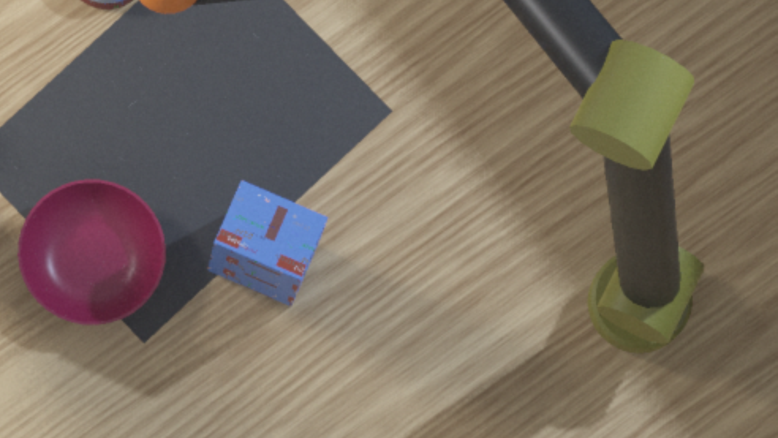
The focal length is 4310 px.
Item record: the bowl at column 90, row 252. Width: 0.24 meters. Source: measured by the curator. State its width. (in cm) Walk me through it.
Actual size = 24.0 cm (as stated)
No estimate is needed, so the answer is 24.0 cm.
